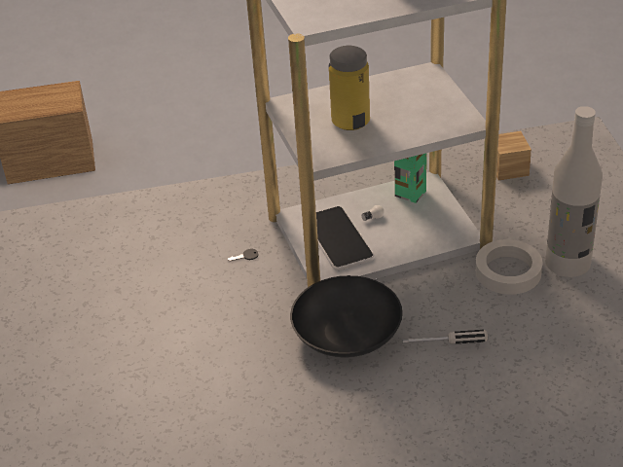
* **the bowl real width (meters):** 0.17
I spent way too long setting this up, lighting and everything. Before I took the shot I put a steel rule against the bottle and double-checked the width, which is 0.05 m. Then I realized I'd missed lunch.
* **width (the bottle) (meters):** 0.05
